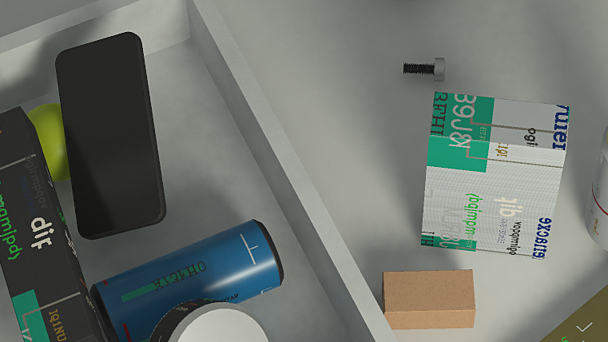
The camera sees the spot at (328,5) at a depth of 1.5 metres.
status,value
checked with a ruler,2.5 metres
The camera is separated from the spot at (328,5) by 2.5 metres.
